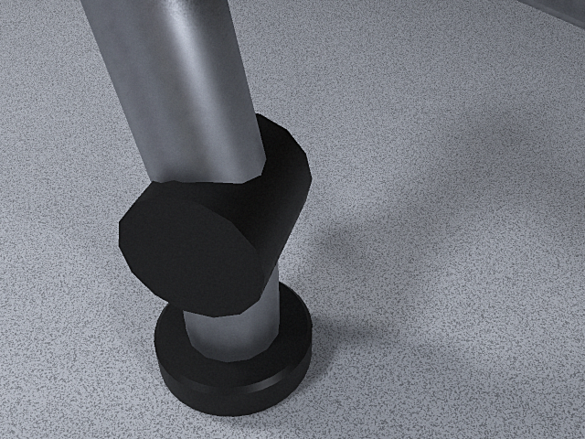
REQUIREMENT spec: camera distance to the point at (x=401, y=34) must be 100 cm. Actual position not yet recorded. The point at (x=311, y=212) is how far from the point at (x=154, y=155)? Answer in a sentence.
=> The vector from the point at (x=154, y=155) to the point at (x=311, y=212) has a length of 31.7 cm.
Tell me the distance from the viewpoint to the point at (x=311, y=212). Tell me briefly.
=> The point at (x=311, y=212) is at a depth of 62.6 cm.
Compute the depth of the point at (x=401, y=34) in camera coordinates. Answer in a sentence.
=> Measured from the camera, the point at (x=401, y=34) is 102.4 cm away.
